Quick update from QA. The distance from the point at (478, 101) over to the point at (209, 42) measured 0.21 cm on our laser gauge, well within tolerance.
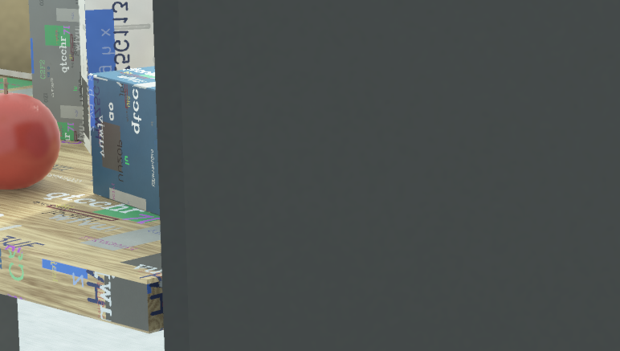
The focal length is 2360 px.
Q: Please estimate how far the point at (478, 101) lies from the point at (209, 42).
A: I think there's been a mix-up: it looks like 0.21 m, not 0.21 cm.
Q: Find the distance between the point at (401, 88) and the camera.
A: ~1.31 m
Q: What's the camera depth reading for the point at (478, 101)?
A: ~1.36 m
